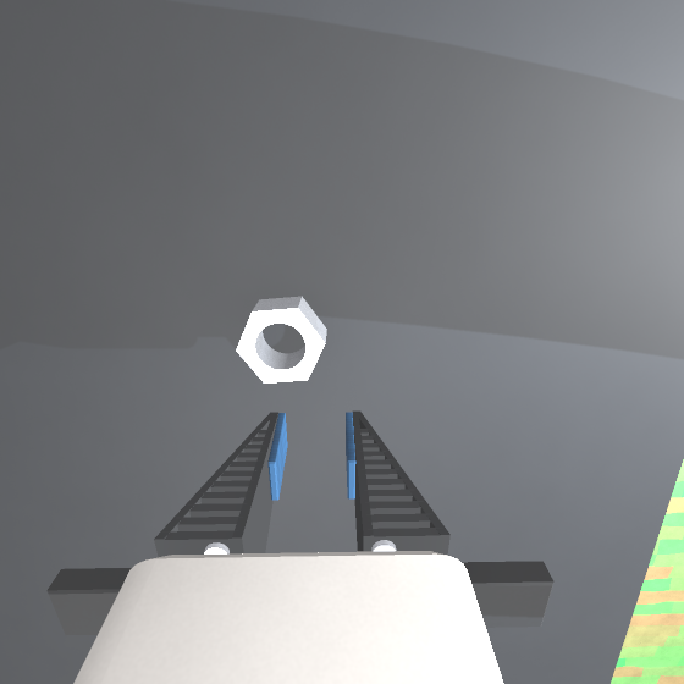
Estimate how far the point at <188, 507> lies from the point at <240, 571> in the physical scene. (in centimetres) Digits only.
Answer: 3.1
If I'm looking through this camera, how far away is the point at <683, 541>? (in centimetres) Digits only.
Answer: 123.7
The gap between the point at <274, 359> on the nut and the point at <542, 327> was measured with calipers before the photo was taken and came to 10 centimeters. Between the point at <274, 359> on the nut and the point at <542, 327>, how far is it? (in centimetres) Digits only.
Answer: 10
